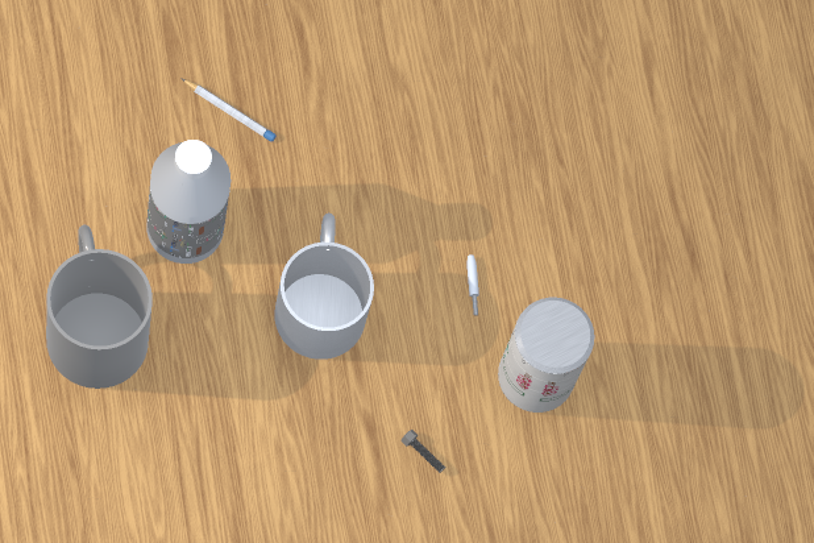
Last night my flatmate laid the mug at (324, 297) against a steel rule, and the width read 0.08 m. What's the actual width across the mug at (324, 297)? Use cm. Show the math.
Physical size ≈ 8.0 cm (as stated)
Answer: 8.0 cm
